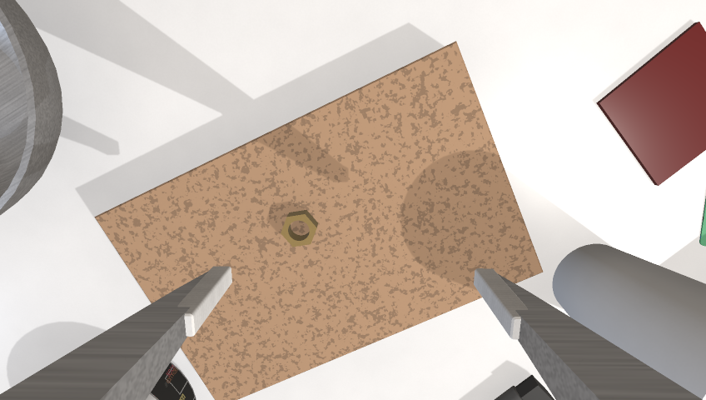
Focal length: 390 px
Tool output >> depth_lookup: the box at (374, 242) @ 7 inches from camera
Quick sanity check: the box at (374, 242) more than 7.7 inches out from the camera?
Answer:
no
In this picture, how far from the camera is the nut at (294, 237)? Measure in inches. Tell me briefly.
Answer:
That's 6.8 inches.
